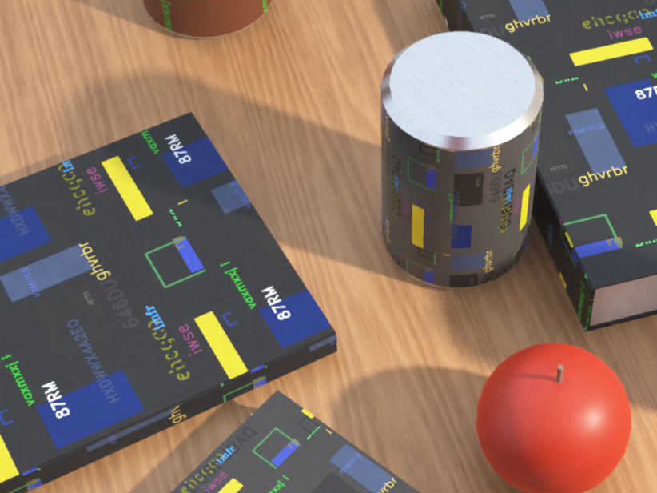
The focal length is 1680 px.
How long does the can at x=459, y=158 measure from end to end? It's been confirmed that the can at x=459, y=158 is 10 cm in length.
10 cm.

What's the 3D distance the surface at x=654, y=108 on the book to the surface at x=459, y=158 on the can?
Approx. 12.2 cm.

